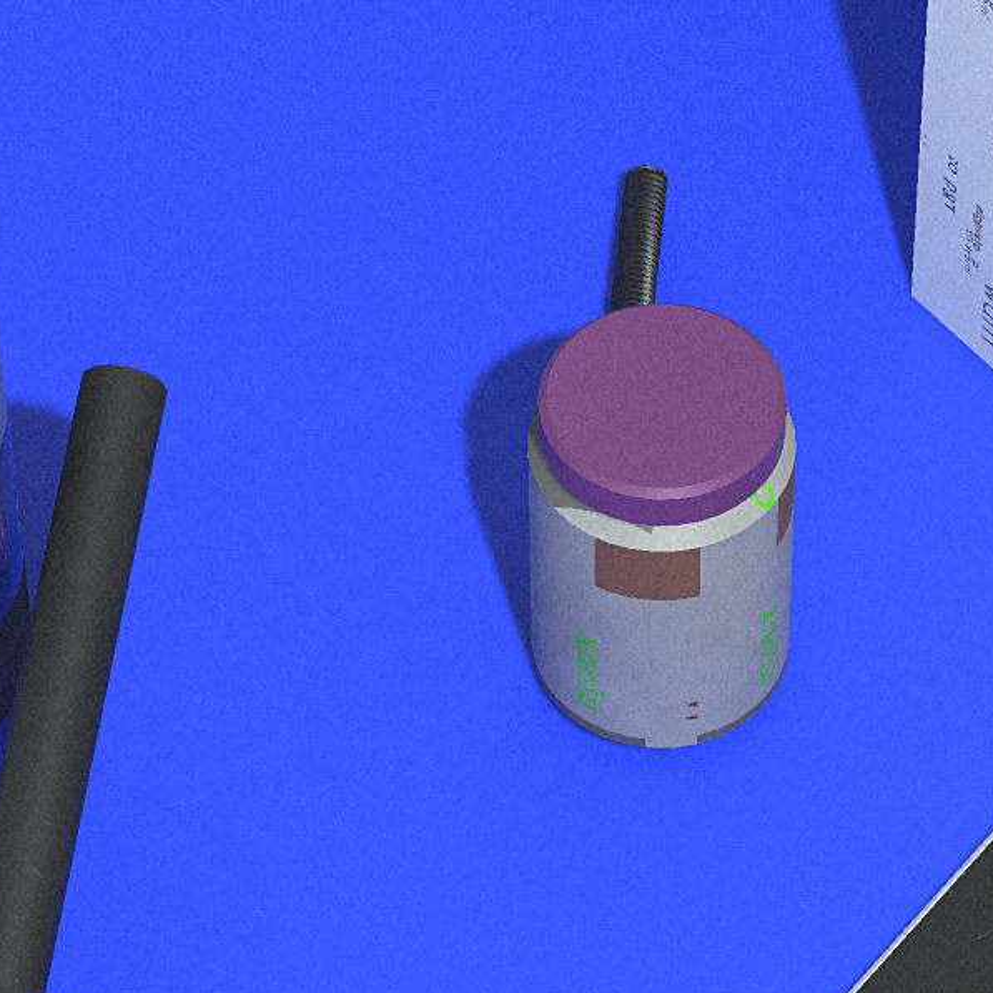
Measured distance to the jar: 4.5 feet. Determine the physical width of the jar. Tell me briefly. 0.2 feet wide.
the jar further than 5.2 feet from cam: nope
